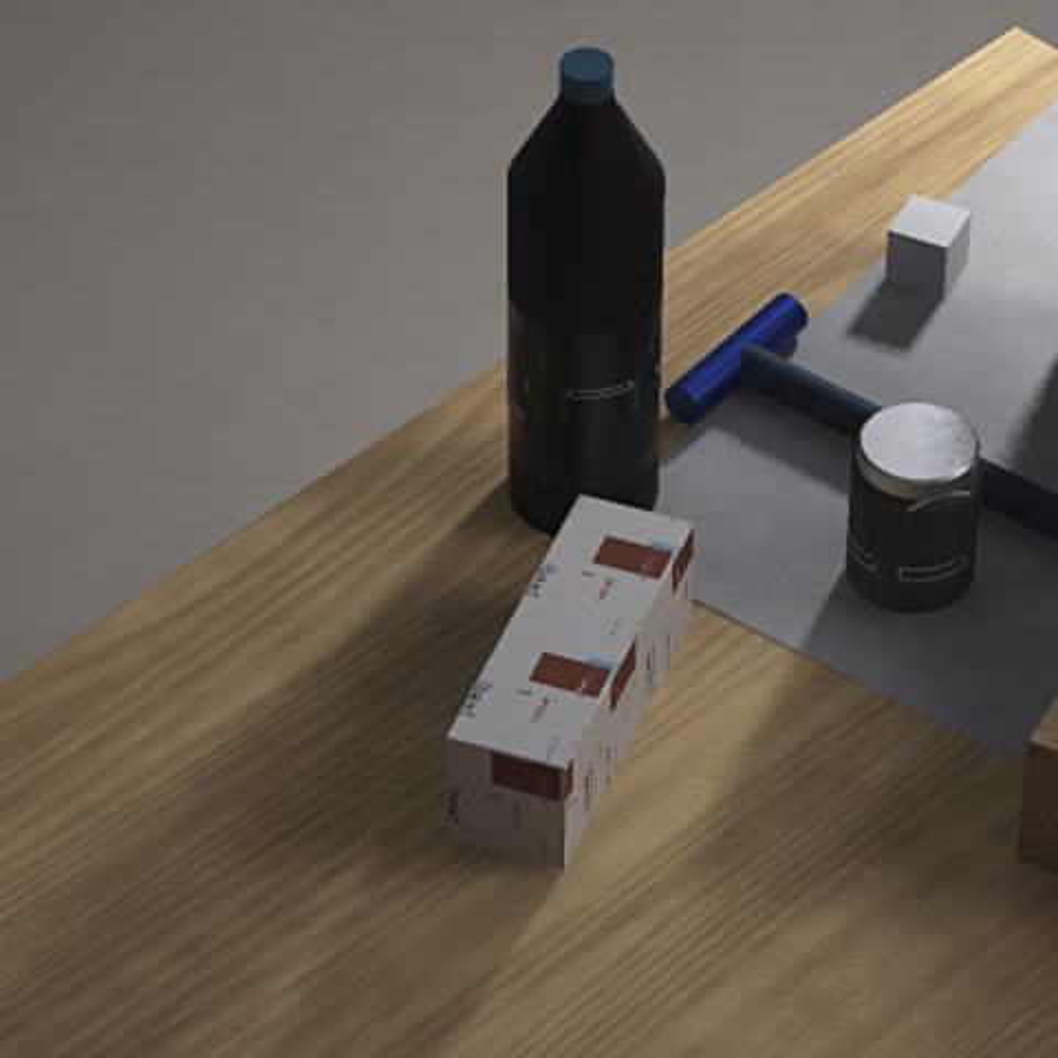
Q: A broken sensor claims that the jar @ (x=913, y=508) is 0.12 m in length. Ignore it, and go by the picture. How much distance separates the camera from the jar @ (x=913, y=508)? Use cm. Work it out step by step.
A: Physical size: about 11.9 cm
Opposite edges: (906, 612), (922, 403)
Apparent size = sqrt((922 - 906)^2 + (612 - 403)^2) = 210 px
Focal length: about 4960 px
Depth = focal length * physical size / apparent size = 4960 * 11.9 / 210 = 281.1 cm
